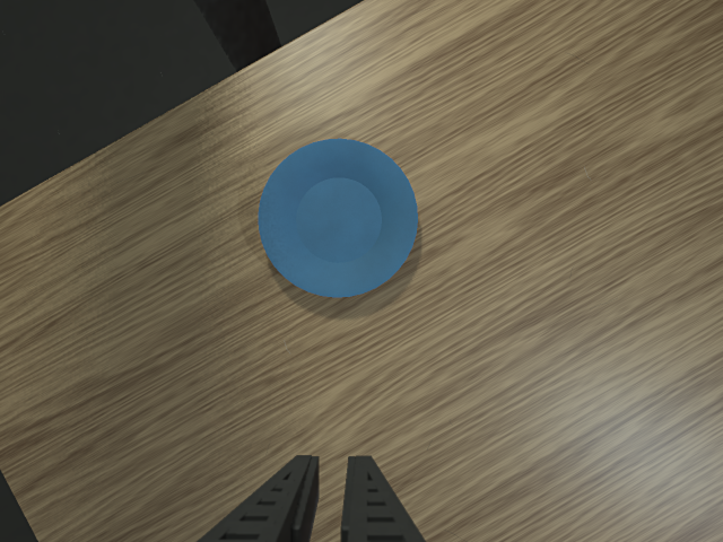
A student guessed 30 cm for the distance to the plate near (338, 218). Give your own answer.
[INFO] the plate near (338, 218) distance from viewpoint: 33.7 cm.
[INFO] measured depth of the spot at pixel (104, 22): 108.8 cm.
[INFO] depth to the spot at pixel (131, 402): 33.7 cm.
